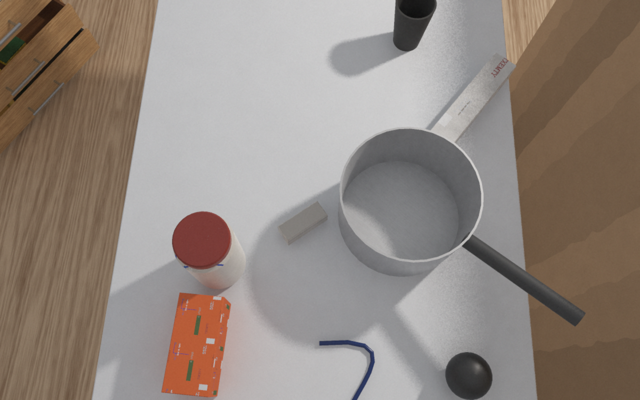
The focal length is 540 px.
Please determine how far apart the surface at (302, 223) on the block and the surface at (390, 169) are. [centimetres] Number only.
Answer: 17.4
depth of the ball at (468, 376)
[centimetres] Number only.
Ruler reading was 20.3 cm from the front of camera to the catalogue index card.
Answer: 71.4
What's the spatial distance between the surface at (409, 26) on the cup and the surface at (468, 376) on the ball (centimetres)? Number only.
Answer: 54.6
